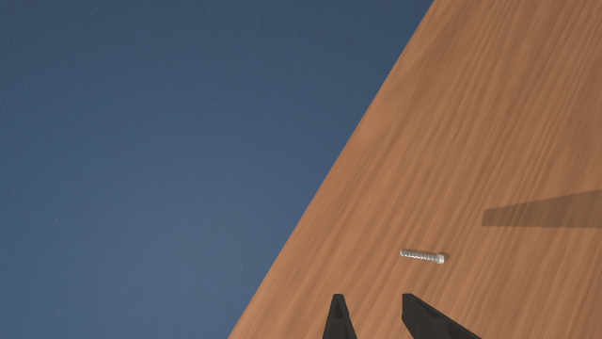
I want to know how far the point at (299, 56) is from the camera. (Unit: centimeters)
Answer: Around 114.4 cm
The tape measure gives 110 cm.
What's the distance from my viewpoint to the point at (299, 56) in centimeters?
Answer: 110 cm
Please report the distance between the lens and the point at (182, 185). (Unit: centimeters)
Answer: Around 99.3 cm
